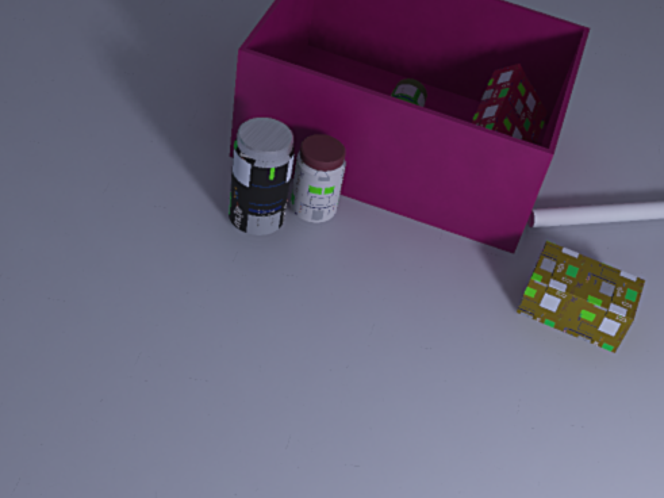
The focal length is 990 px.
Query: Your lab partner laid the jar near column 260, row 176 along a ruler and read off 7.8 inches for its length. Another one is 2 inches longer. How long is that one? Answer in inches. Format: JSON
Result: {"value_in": 9.8}
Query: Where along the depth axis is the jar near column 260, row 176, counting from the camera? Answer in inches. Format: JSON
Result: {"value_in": 62}
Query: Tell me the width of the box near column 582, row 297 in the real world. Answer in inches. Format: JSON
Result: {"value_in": 6.8}
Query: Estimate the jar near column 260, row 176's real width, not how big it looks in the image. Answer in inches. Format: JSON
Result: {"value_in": 3.7}
